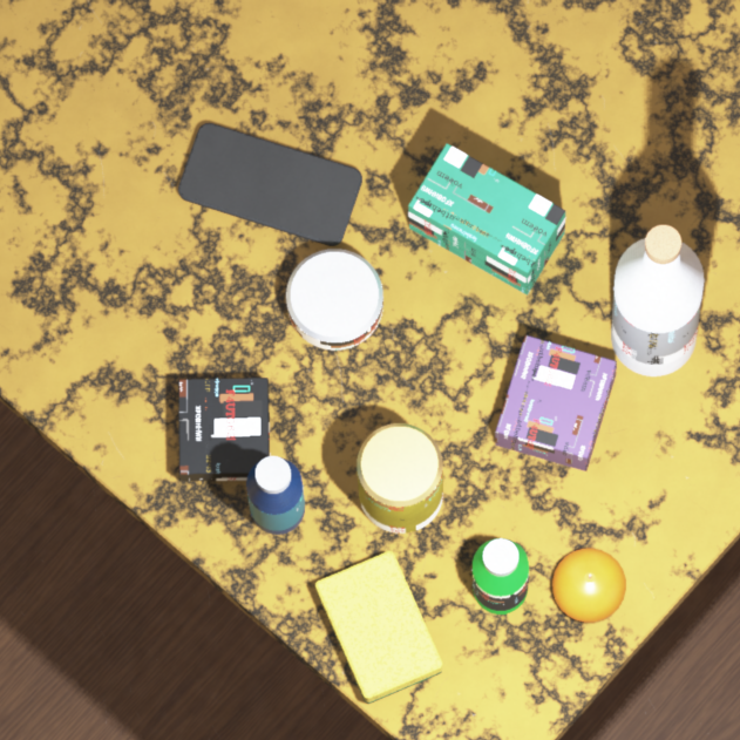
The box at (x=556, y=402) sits 5.44 m from the camera.
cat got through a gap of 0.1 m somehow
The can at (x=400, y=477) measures 0.07 m across.
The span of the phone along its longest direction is 0.15 m.
